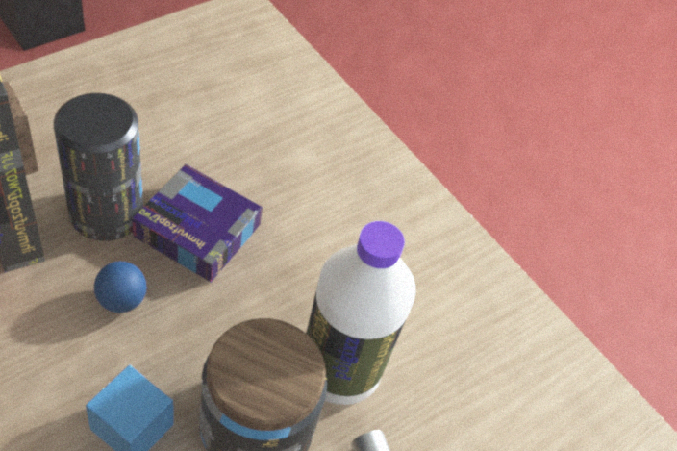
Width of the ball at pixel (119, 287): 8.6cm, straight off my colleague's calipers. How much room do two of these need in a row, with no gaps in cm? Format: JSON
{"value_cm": 17.2}
